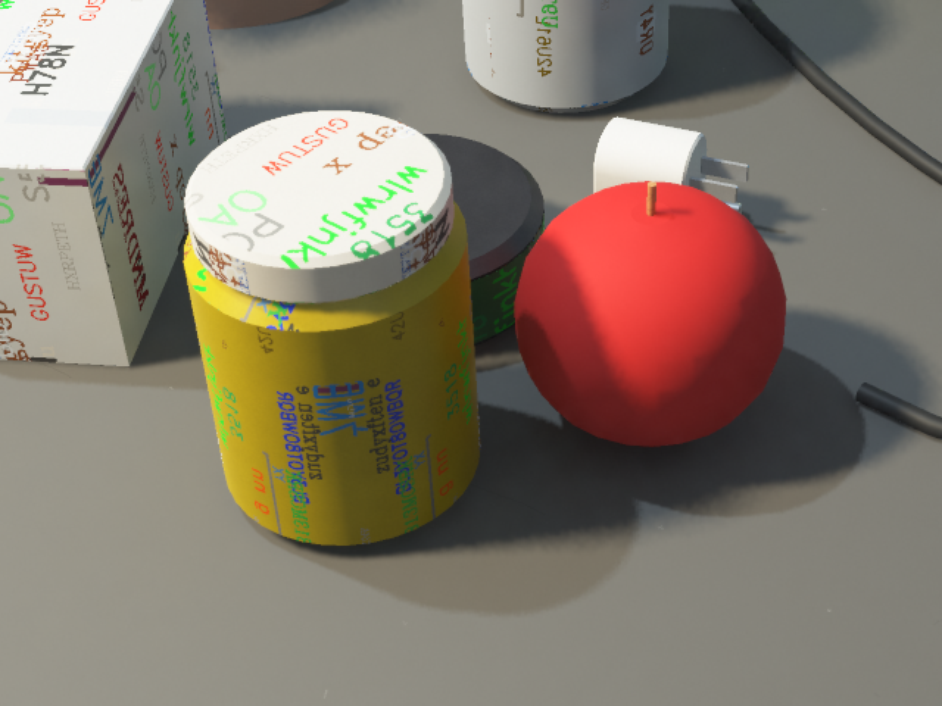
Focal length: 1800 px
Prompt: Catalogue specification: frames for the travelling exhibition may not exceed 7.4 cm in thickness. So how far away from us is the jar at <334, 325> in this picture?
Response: Maybe 45.9 cm.

